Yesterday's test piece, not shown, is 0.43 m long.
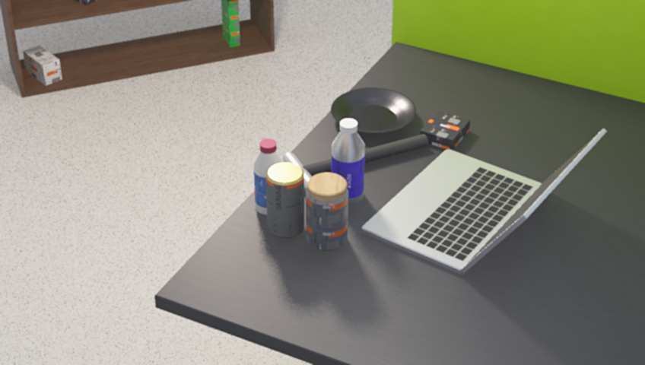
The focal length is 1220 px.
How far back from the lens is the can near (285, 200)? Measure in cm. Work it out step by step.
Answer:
Actual size ≈ 13.3 cm
Endpoints: (284, 163), (285, 238)
Size in pixels = √((285 - 284)² + (238 - 163)²) = 75 px
Depth = focal length · actual size / size in pixels = 1220 · 13.3 / 75 = 216.3 cm
